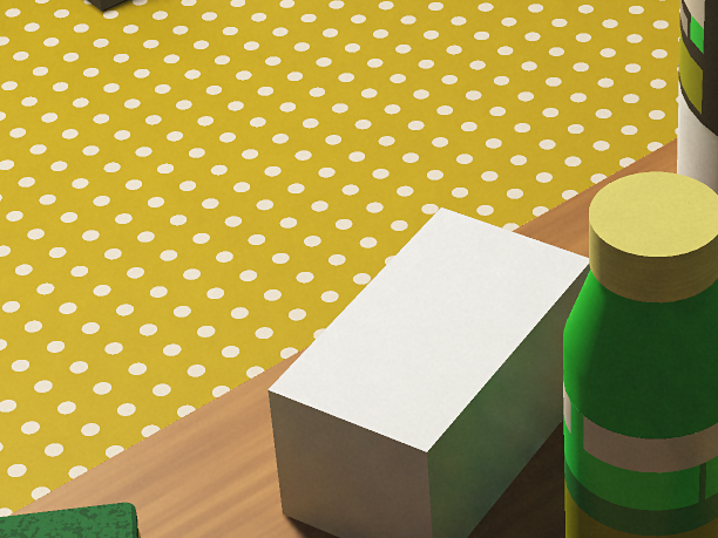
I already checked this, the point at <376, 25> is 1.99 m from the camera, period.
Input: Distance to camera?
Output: 1.99 m.
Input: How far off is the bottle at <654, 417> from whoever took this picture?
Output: 0.56 m.
